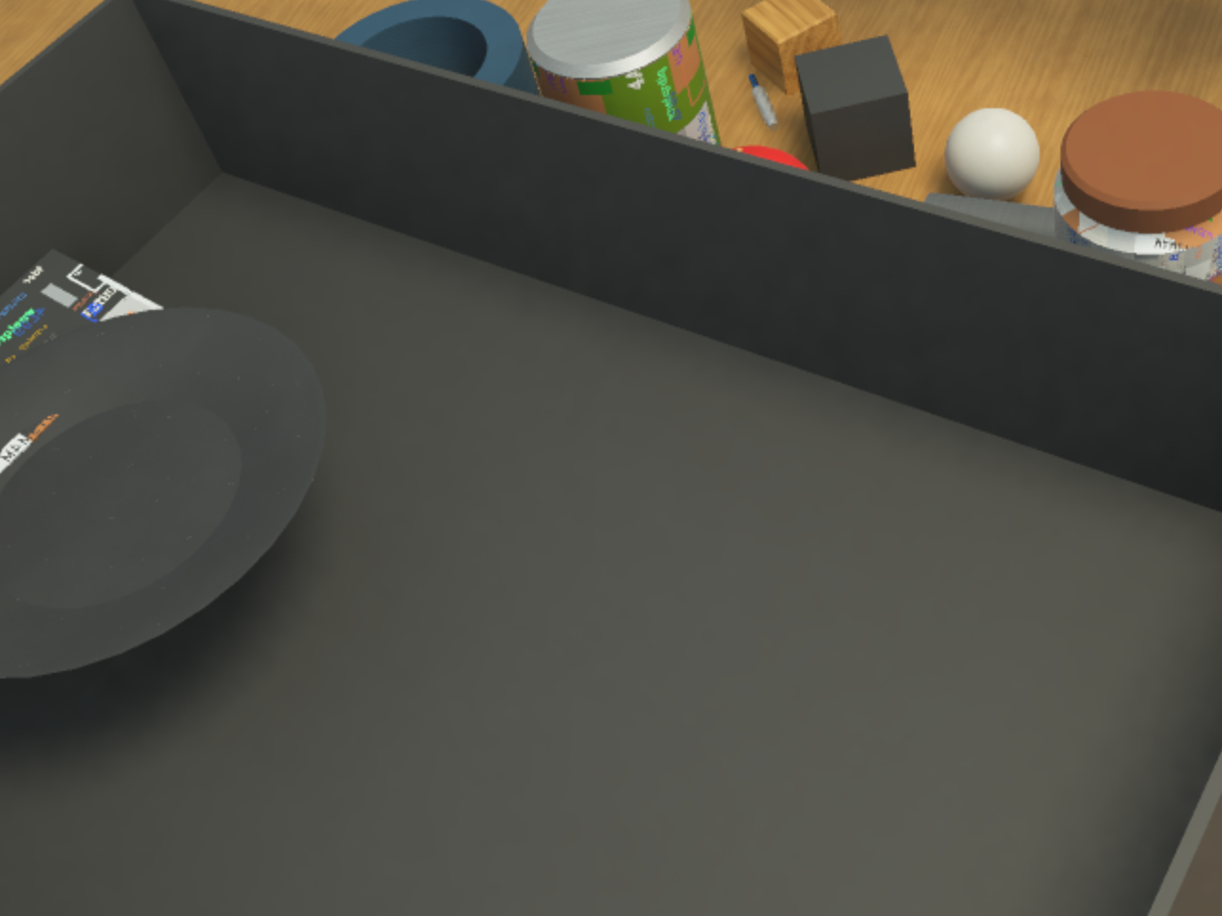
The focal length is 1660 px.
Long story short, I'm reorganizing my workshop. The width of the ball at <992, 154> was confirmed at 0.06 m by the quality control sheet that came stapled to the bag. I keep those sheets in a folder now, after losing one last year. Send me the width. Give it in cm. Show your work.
Real span ~ 6.0 cm, as given
No estimate is needed, so the answer is 6.0 cm.
